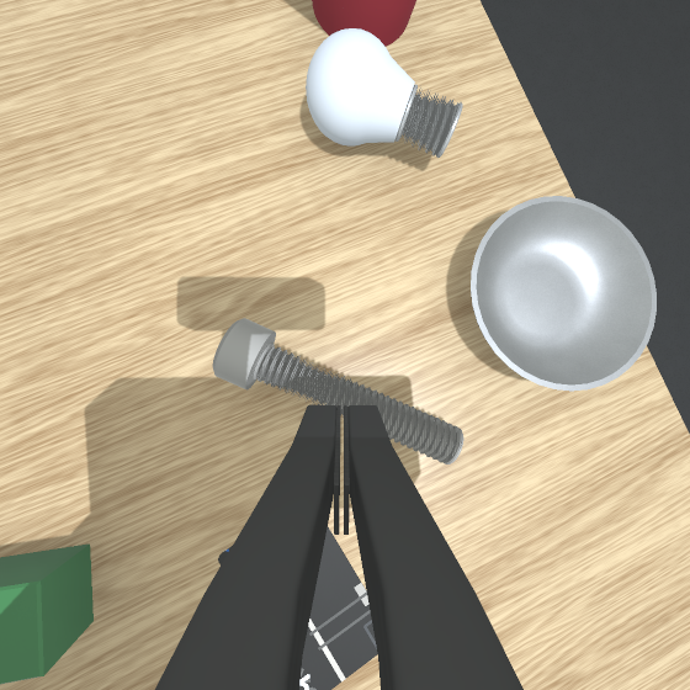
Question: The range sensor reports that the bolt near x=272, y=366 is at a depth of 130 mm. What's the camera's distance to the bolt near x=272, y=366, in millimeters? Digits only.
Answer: 130

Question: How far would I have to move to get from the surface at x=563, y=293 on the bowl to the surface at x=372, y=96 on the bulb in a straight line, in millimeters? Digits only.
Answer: 132

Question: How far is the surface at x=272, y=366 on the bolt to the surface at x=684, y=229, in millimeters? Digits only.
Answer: 1454

